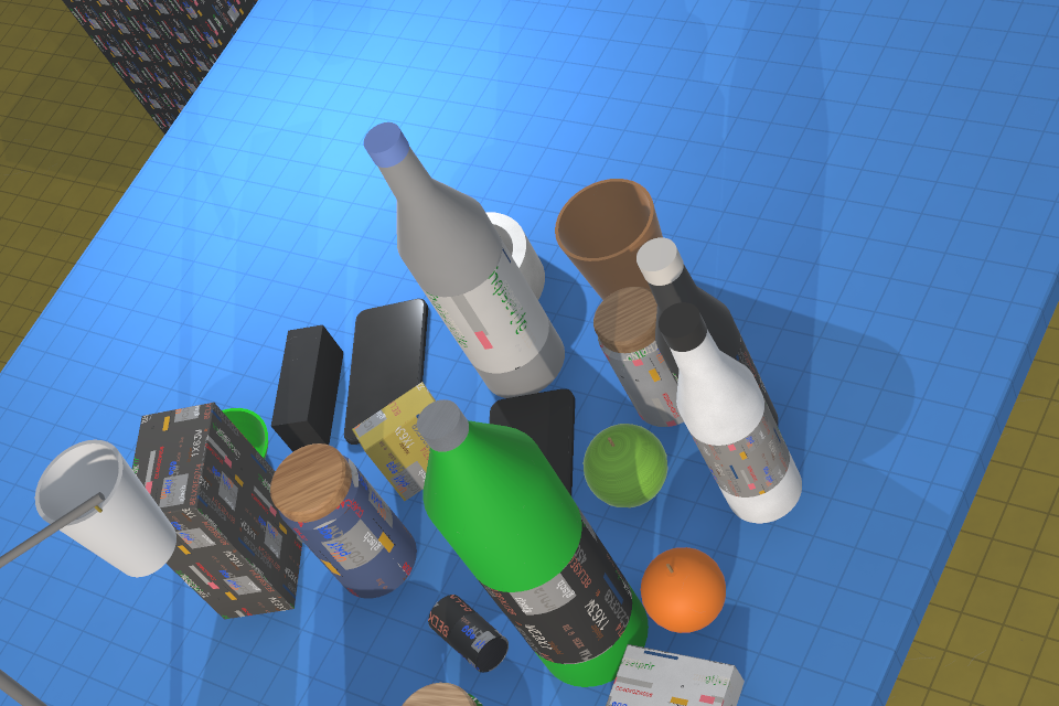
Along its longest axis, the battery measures 0.07 m.
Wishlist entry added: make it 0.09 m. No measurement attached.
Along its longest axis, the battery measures 0.07 m.
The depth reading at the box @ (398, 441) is 1.53 m.
